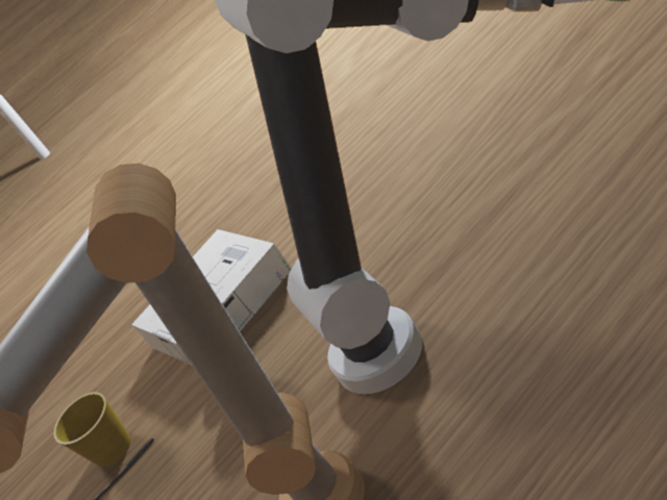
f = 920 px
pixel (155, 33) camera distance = 2521 mm
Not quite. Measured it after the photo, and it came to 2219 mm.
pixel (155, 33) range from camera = 2219 mm
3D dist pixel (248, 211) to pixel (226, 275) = 215 mm
